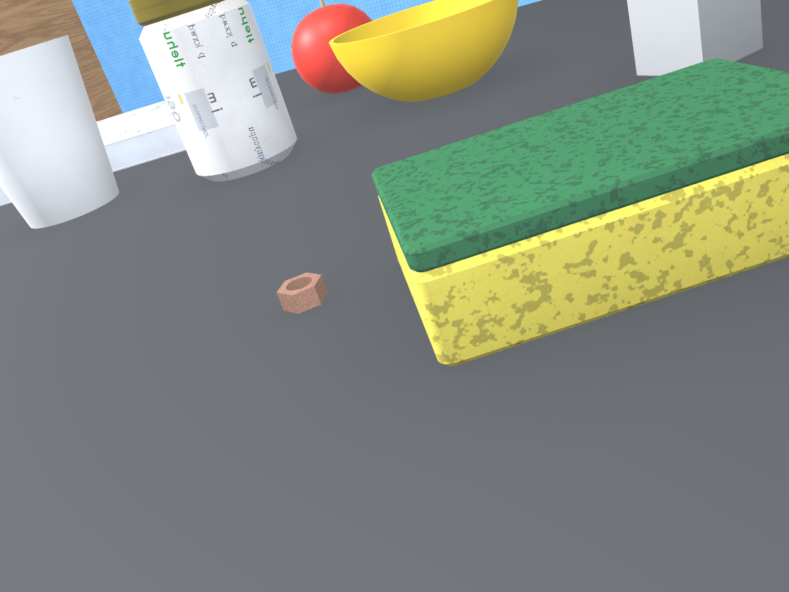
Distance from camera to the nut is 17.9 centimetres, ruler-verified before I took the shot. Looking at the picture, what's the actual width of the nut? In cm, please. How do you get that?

Distance from the camera = 17.9 cm (as stated)
Edge pixels: (280, 302), (324, 284)
Size in the image = sqrt((324 - 280)^2 + (302 - 284)^2) = 48 px
Focal length: about 720 px
Physical size = distance from the camera * size in the image / focal length = 17.9 * 48 / 720 = 1.2 cm
